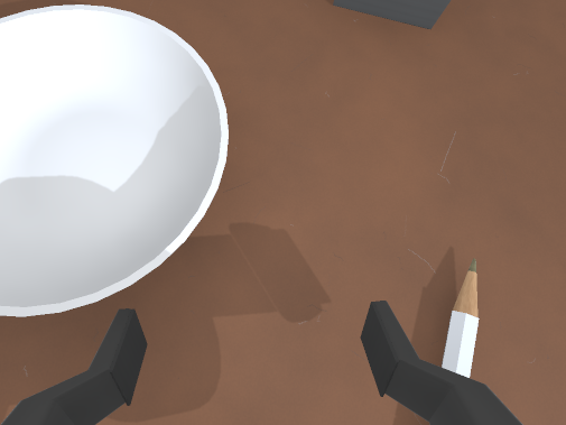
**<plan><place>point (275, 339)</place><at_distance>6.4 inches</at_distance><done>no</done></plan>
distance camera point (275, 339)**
5.2 inches

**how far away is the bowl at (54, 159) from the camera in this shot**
5.4 inches

